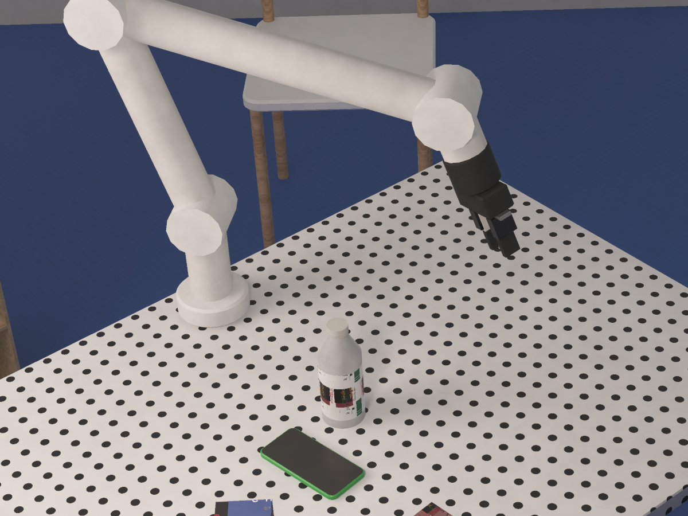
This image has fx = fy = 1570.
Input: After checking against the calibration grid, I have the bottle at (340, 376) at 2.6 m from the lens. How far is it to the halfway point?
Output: 1.3 m
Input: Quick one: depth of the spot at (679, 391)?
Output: 2.7 m
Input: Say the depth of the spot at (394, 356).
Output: 2.82 m
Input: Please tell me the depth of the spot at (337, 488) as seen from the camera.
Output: 2.54 m
